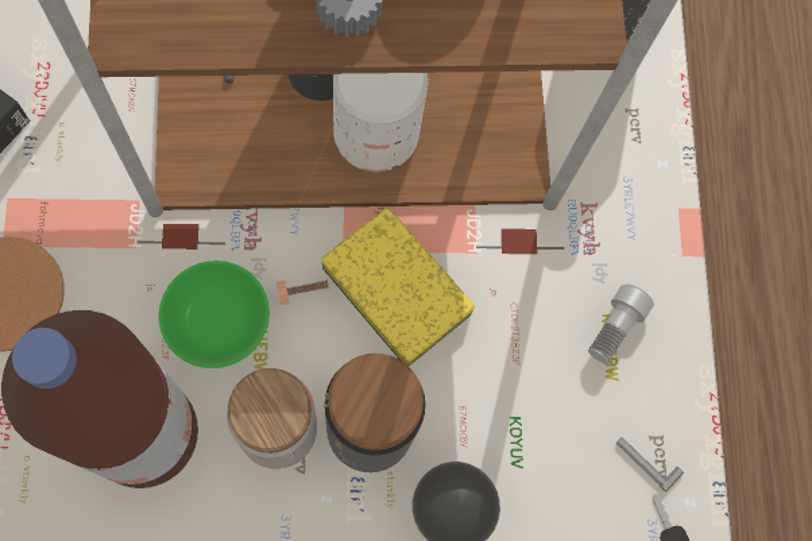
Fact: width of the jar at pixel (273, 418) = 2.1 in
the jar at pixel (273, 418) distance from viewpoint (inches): 25.6
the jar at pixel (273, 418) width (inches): 2.1
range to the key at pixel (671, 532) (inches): 28.4
